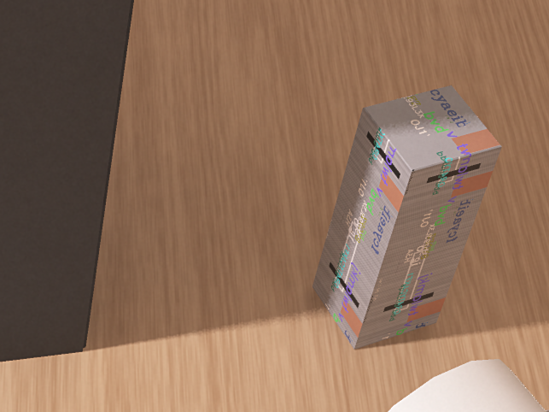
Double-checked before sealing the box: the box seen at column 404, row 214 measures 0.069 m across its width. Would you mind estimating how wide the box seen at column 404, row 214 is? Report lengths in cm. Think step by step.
Physical size: about 6.9 cm (as stated)
Answer: 6.9 cm
